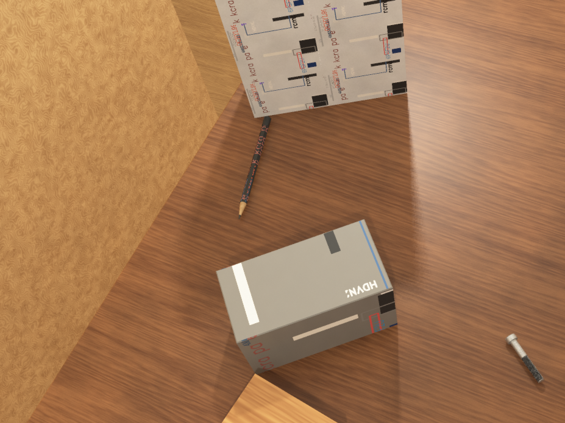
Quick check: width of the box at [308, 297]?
12.8 centimeters
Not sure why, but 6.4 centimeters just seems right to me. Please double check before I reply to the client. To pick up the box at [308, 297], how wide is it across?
12.8 centimeters
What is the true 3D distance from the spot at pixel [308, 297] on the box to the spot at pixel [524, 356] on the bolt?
18.4 centimeters
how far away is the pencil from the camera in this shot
77.8 centimeters
